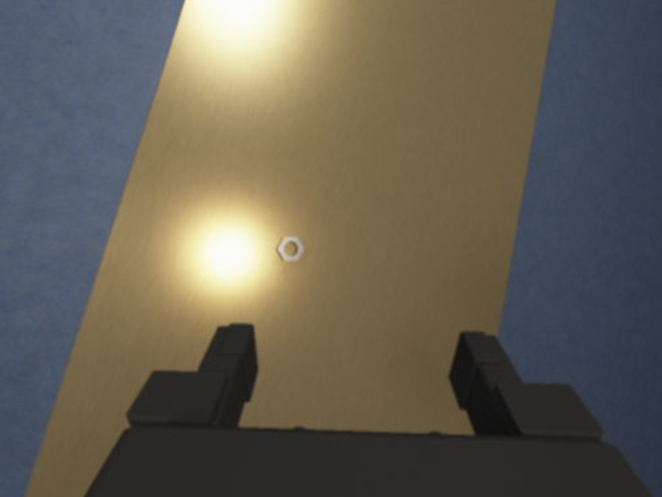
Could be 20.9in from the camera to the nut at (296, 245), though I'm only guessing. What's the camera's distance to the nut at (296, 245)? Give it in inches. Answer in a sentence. That's 15in.
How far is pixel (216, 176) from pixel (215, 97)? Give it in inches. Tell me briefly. ~3.3in
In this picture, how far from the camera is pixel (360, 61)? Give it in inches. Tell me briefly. Around 16.7in.
